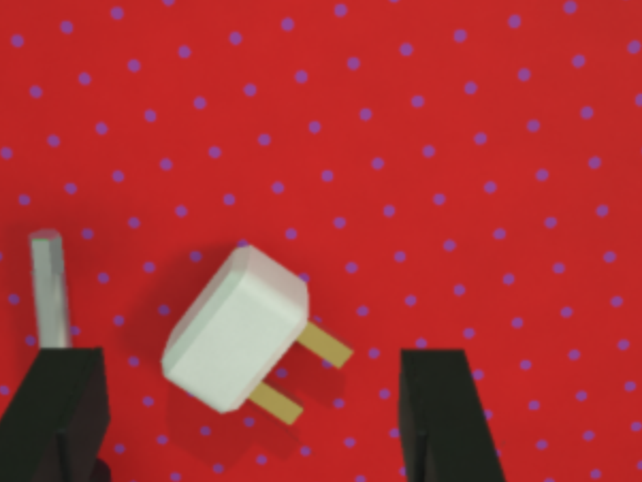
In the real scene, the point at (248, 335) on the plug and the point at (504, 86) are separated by 0.089 meters, point to point.
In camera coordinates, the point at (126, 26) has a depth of 0.208 meters.
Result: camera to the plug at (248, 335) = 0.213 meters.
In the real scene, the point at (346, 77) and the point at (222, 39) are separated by 0.032 meters, point to point.
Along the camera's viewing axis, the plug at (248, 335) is 0.213 meters out.
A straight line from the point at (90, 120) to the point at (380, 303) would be 0.092 meters long.
